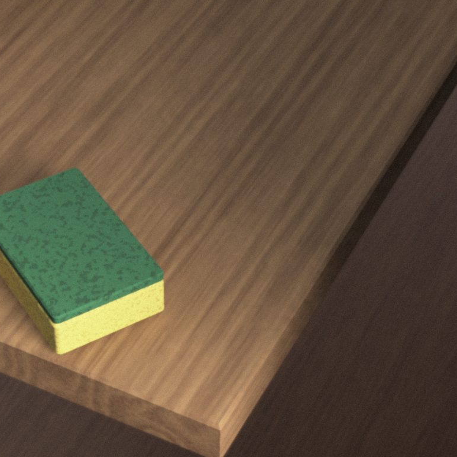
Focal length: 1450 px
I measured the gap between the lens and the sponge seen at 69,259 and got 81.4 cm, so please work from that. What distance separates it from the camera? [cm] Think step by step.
Depth ≈ 81.4 cm (your figure)
There's nothing to calculate: the depth is 81.4 cm.
